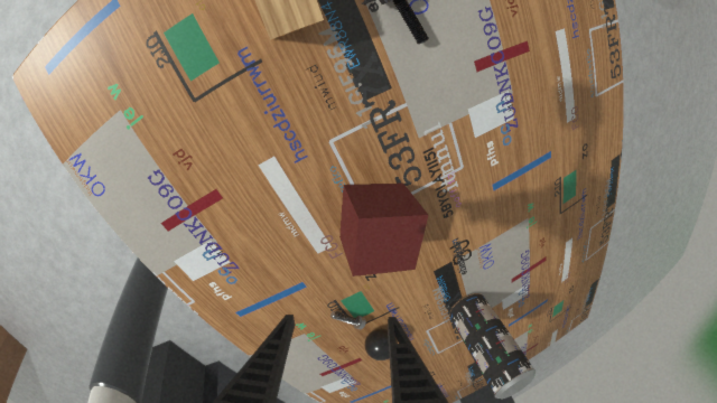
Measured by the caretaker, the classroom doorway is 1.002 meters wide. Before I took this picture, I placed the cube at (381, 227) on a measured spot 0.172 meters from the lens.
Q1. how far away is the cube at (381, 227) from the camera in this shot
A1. 0.172 meters.

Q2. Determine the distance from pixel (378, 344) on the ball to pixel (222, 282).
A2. ~0.142 meters.

